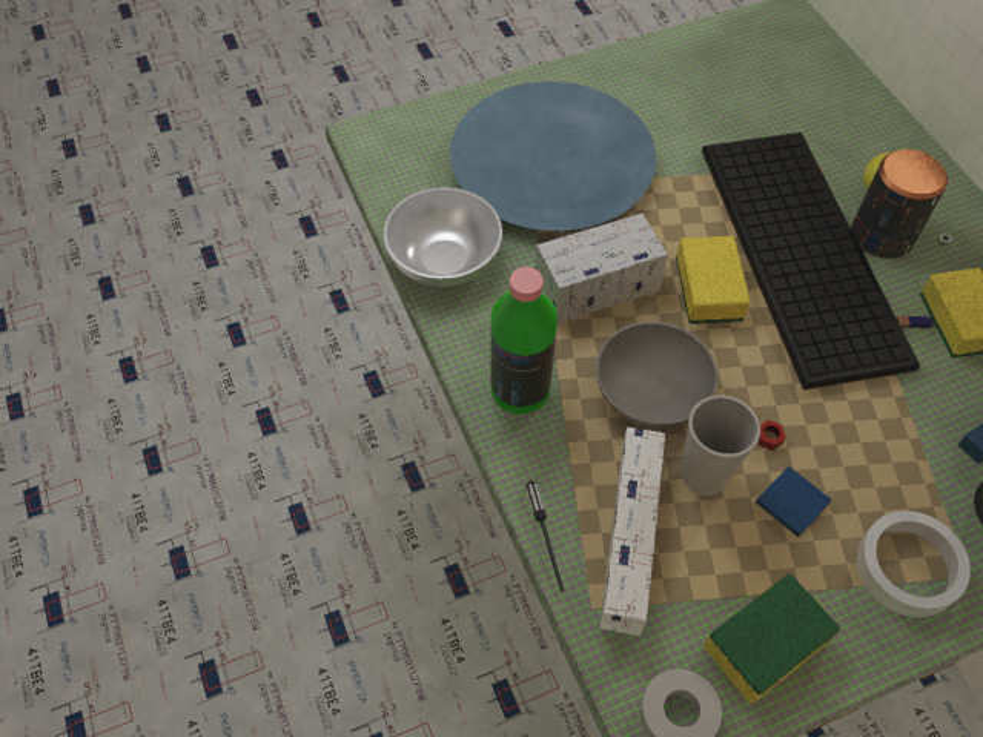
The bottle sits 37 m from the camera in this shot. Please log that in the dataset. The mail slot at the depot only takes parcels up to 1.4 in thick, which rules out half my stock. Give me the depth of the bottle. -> Roughly 37 in. The 37 m figure must have the wrong number or unit.
